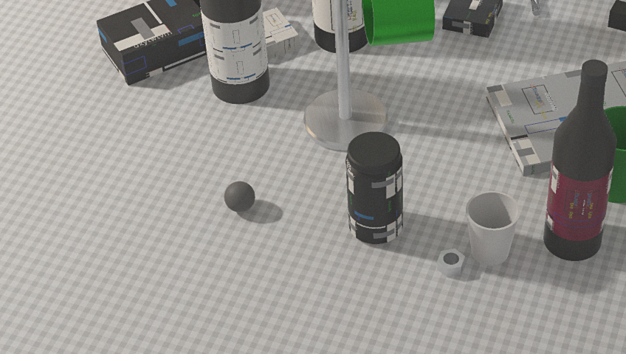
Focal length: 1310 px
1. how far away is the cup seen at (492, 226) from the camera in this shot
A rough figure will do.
Approx. 174 centimetres.
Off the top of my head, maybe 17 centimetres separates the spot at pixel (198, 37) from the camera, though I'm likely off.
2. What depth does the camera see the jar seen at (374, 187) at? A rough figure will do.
Approx. 167 centimetres.
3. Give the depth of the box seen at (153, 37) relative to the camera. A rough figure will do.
Approx. 199 centimetres.
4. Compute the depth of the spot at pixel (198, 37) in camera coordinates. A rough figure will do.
Approx. 202 centimetres.
